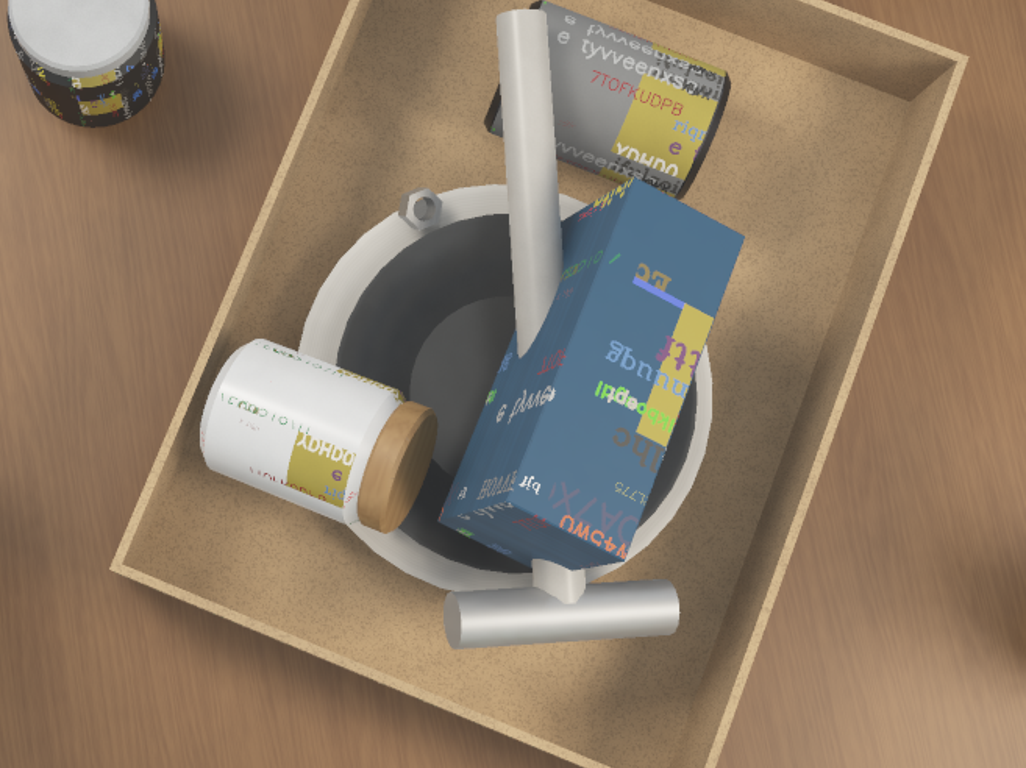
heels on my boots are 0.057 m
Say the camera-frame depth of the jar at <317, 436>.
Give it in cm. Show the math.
Actual size ≈ 11.3 cm
Edges: (210, 392), (424, 478)
Size in the image = √((424 - 210)² + (478 - 392)²) = 231 px
Focal length ≈ 1900 px
Depth = focal length × actual size / size in the image = 1900 × 11.3 / 231 = 92.9 cm
